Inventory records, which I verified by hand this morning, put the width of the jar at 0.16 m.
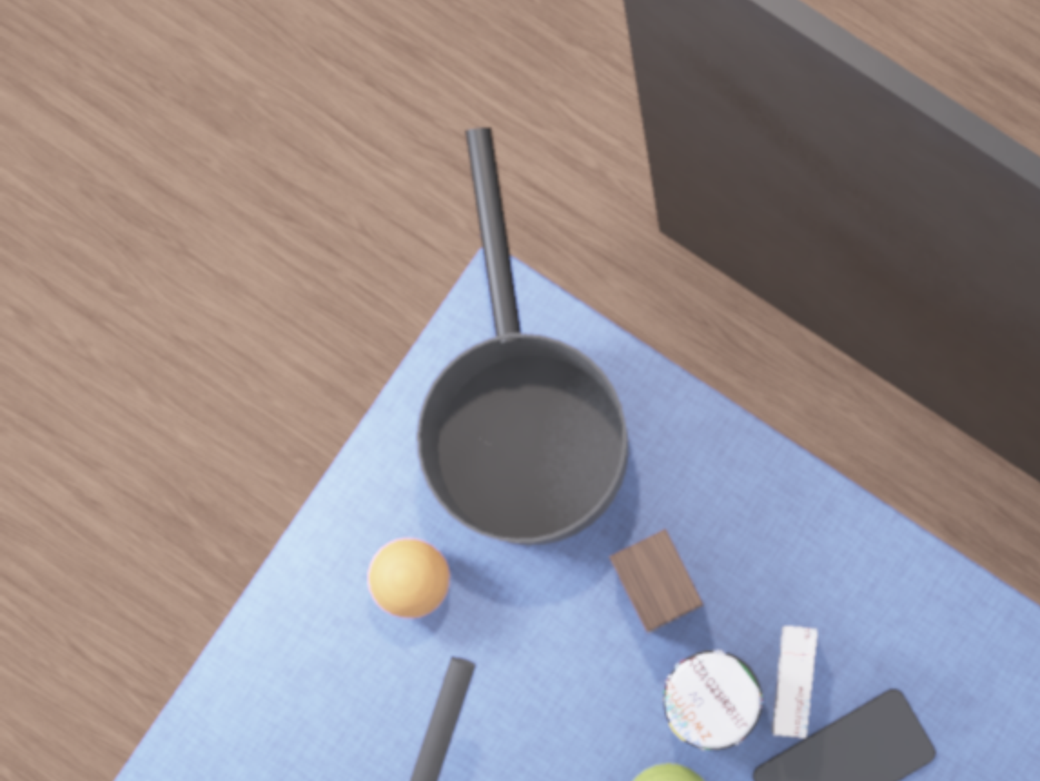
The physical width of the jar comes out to 0.16 m.
